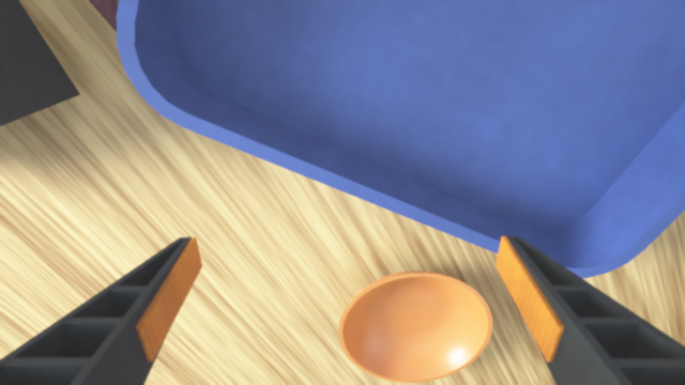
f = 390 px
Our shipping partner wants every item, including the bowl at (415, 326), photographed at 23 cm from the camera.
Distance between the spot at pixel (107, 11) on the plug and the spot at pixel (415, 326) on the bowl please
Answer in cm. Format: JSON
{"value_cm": 28.8}
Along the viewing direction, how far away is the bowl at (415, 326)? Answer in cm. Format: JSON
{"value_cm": 30.6}
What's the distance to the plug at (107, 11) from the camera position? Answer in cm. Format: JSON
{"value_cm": 19.8}
